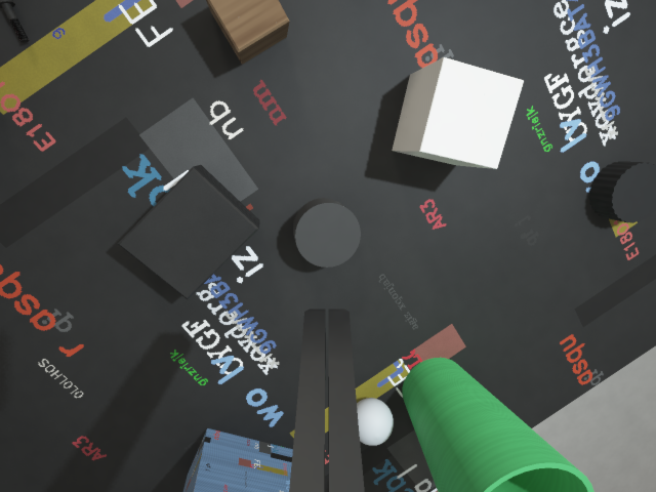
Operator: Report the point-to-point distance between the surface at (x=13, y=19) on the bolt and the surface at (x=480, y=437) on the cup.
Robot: Approximately 12.6 inches.
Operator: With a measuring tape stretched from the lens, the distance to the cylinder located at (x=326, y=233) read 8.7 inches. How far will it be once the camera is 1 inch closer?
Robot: That would be 7.7 inches.
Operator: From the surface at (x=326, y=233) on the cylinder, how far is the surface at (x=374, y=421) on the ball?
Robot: 5.4 inches
